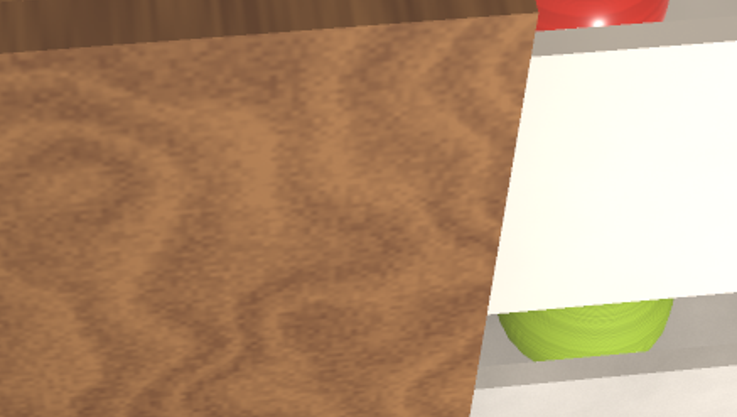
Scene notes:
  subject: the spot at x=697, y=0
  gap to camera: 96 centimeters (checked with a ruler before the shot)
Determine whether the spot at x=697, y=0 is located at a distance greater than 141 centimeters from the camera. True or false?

False.

